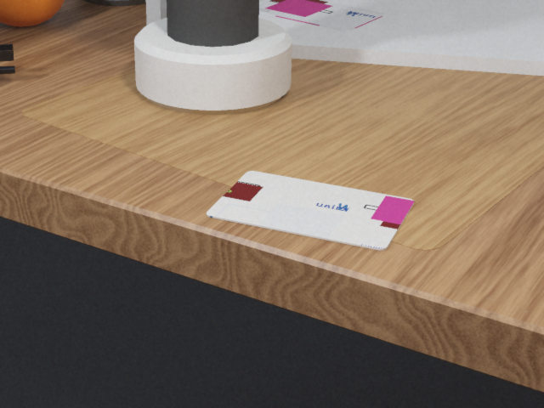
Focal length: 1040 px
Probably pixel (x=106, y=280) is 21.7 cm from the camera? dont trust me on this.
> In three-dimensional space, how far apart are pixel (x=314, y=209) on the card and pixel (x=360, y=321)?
6.6 cm
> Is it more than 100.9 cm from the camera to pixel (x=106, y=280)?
yes
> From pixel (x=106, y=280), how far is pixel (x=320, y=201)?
119.2 cm
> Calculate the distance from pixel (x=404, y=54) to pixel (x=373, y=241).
24.7 cm
